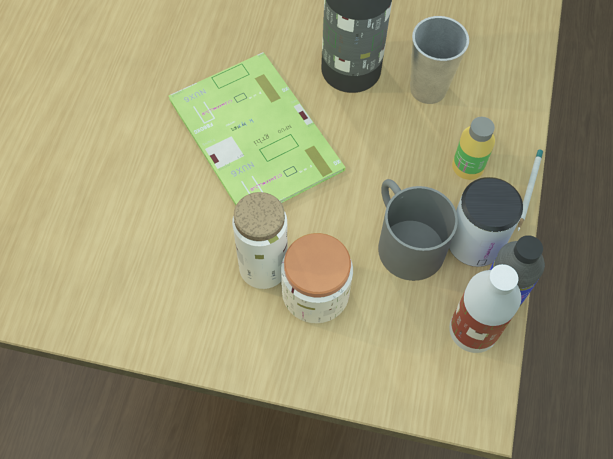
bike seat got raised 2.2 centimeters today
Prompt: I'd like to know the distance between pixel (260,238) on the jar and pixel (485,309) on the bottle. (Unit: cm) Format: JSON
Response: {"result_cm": 25.9}

